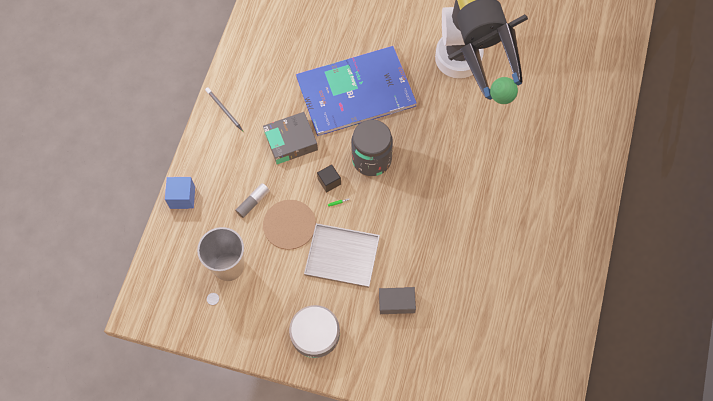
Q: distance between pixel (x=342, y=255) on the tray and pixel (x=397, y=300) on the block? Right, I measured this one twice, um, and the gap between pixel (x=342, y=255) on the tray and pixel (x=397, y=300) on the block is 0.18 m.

It's 0.18 m.

